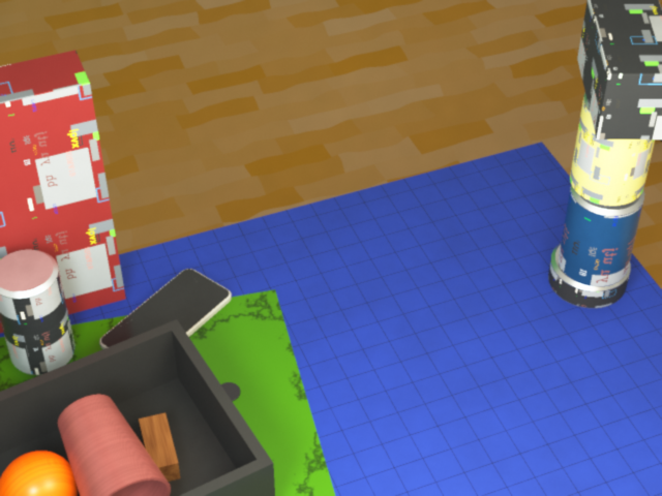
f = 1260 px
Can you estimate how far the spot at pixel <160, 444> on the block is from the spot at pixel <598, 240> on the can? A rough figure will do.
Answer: About 48 centimeters
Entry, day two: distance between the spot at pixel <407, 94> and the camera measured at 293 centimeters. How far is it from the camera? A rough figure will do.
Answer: 293 centimeters
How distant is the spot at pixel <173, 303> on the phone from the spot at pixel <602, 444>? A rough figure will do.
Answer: About 47 centimeters
